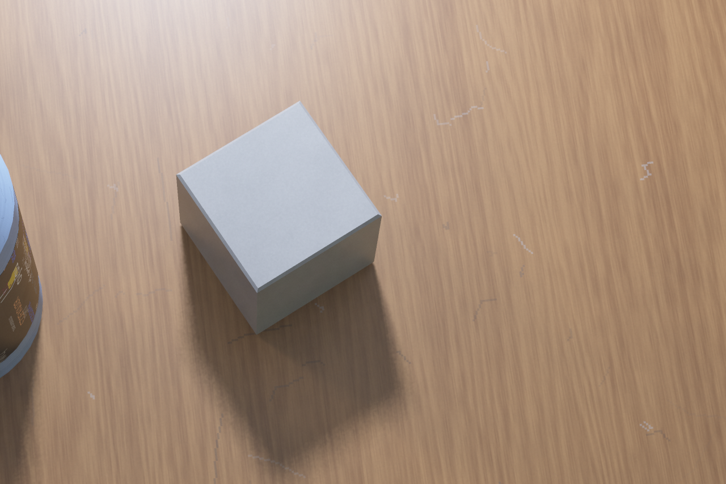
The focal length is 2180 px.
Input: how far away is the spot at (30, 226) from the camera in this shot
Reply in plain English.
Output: Depth: 0.784 meters.
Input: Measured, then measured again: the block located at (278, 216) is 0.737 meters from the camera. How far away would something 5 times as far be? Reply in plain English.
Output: It works out to 3.685 meters.
